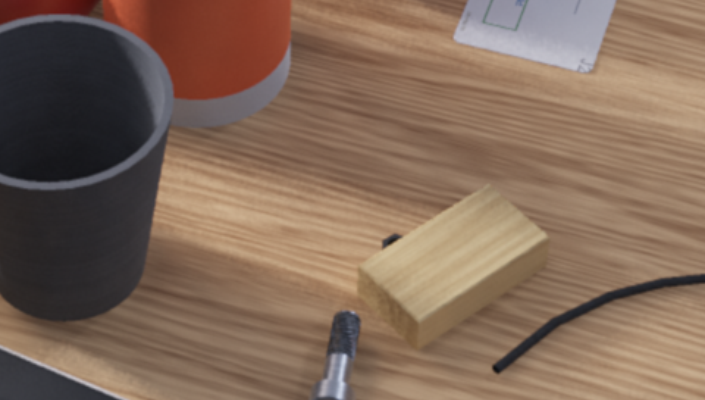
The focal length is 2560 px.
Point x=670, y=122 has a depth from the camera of 951 mm.
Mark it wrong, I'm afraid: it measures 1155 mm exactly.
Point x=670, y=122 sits 1155 mm from the camera.
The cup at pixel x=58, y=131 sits 1082 mm from the camera.
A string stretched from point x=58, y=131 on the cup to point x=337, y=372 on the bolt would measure 161 mm.
